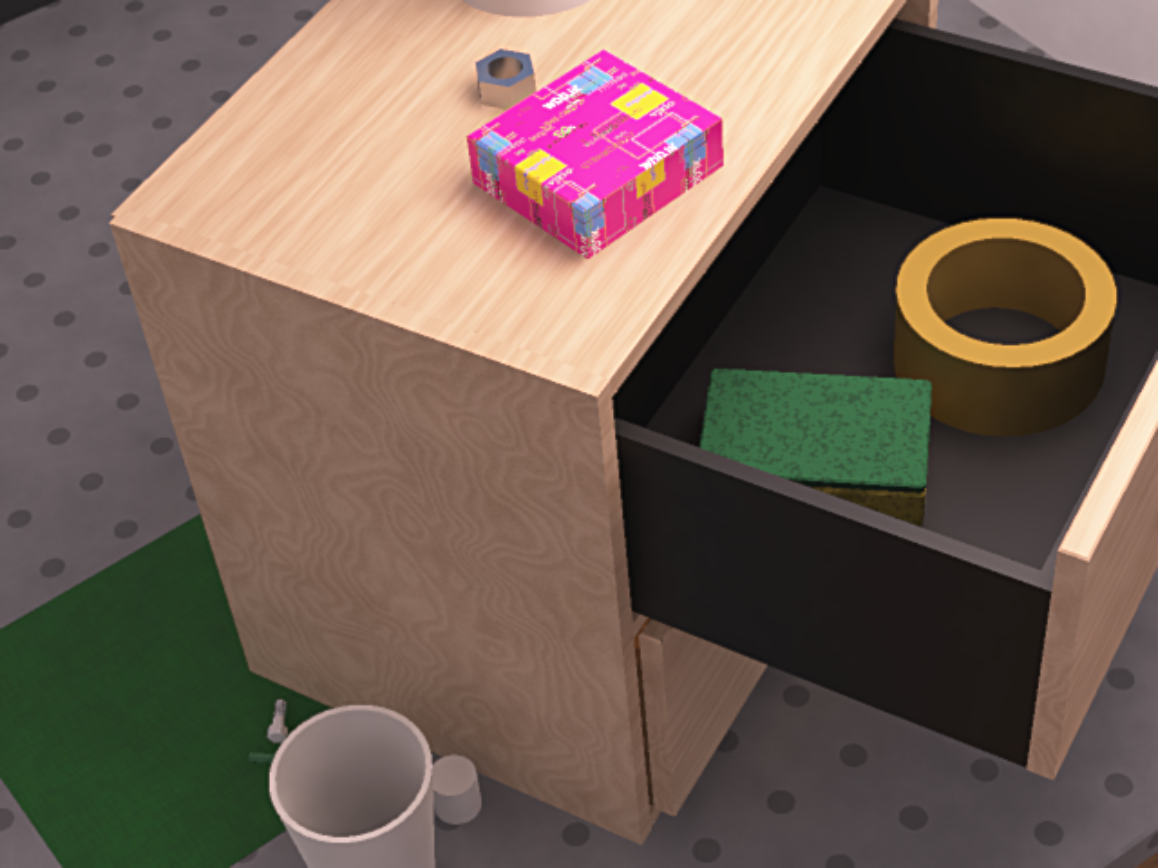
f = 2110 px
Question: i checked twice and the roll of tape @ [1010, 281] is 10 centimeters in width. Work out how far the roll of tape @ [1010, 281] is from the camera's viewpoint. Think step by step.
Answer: True size ≈ 10.0 cm (as stated)
Edge pixels: (896, 318), (1109, 336)
Apparent size = √((1109 − 896)² + (336 − 318)²) = 214 px
Distance from the camera = focal length × true size / apparent size = 2110 × 10.0 / 214 = 98.6 cm
